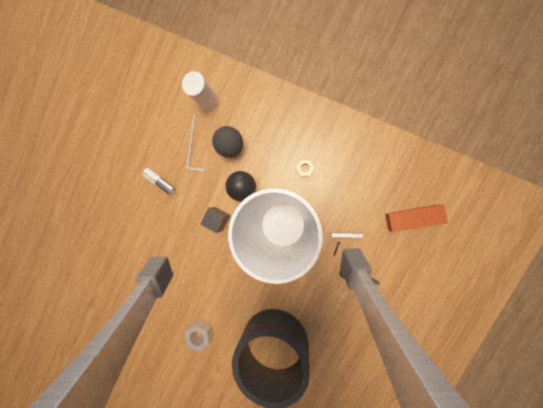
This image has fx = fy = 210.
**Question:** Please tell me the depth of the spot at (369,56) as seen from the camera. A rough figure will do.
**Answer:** The depth of the spot at (369,56) is 103 cm.

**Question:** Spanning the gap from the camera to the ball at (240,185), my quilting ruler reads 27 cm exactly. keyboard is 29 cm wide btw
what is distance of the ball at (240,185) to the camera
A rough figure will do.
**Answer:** The ball at (240,185) has a depth from the camera of 27 cm.

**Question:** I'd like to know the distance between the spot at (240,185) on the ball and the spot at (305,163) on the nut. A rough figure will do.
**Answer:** In the real scene, the spot at (240,185) on the ball and the spot at (305,163) on the nut are separated by 10 cm, point to point.

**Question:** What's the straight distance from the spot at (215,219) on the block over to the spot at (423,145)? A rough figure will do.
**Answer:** A straight line from the spot at (215,219) on the block to the spot at (423,145) would be 30 cm long.

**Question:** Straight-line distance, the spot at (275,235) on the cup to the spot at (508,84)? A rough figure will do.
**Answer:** The segment joining the spot at (275,235) on the cup and the spot at (508,84) has a length of 149 cm.

